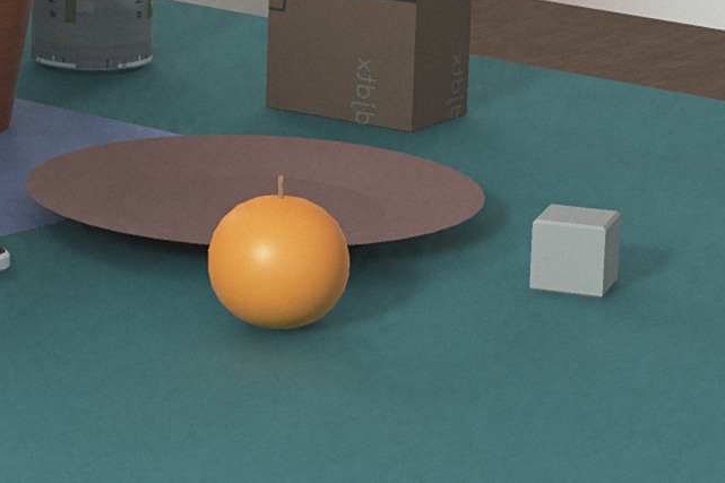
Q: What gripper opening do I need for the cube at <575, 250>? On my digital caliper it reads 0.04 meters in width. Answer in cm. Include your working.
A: Actual size = 4.0 cm (your figure)
So the width is 4.0 cm.
